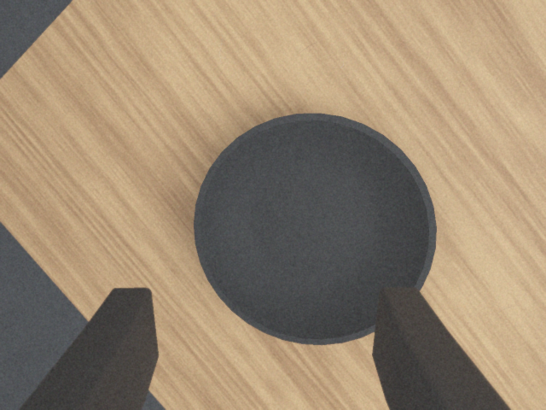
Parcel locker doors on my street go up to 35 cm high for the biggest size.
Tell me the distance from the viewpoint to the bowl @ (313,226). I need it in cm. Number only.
22.2
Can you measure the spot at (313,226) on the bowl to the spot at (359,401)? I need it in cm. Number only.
9.8
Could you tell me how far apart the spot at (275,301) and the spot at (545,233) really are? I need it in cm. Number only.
12.5
